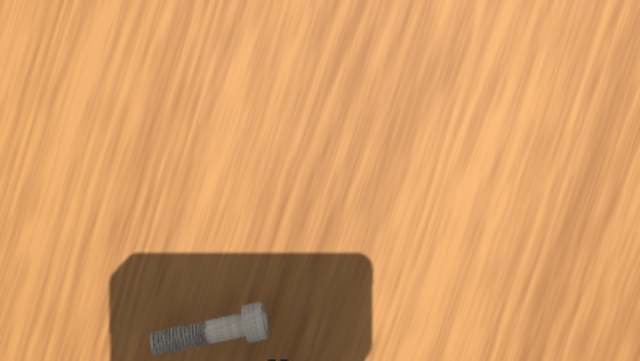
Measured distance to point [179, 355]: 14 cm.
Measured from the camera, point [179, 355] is 14 cm away.
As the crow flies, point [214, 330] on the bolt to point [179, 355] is 1.3 cm.
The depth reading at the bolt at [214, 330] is 13.3 cm.
